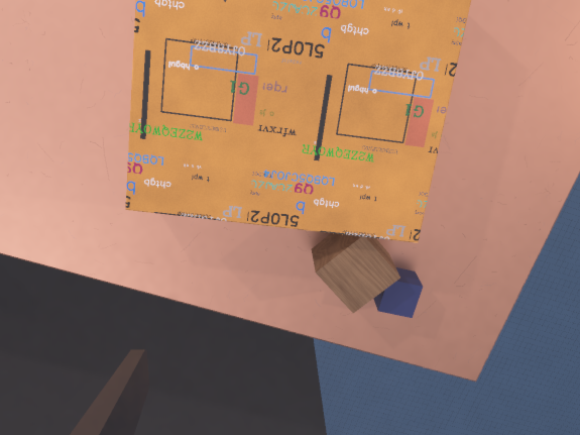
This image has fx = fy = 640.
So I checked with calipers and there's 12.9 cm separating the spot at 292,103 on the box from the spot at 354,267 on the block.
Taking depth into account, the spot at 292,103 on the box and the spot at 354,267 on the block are 12.9 cm apart.
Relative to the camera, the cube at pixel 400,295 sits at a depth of 48.2 cm.
